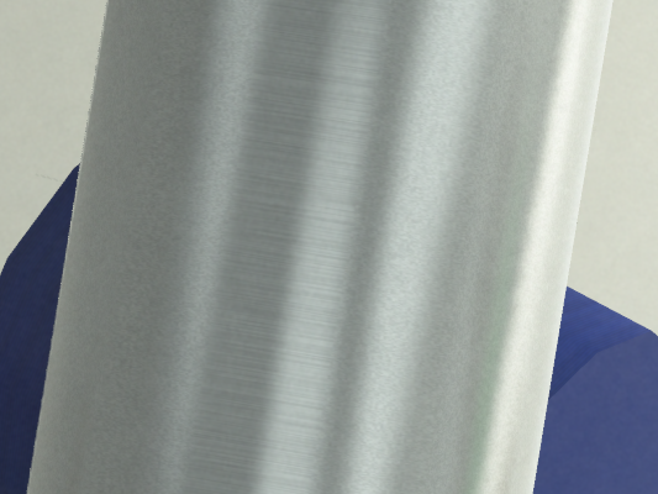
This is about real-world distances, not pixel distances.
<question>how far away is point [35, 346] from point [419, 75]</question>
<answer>16 cm</answer>
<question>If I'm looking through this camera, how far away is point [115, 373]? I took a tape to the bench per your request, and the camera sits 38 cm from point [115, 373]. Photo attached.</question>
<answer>38 cm</answer>
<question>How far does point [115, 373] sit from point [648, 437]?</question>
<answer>18 cm</answer>
